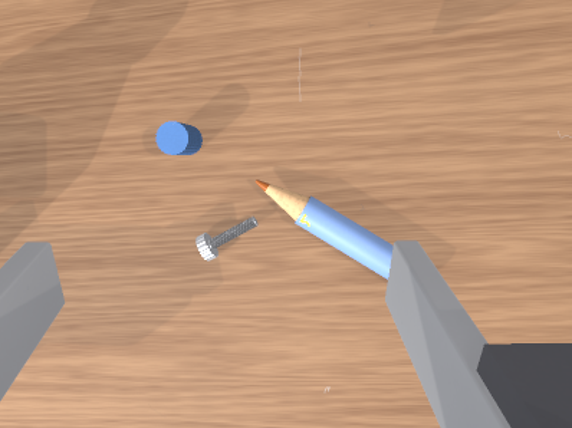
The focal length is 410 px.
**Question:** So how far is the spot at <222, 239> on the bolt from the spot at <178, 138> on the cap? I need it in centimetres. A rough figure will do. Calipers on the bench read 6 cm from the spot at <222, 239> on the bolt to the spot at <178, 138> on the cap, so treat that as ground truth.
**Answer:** 6

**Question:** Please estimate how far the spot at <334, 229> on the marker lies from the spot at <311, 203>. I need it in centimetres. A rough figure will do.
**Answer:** 2

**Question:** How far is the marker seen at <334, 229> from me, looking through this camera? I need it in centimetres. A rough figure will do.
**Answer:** 21

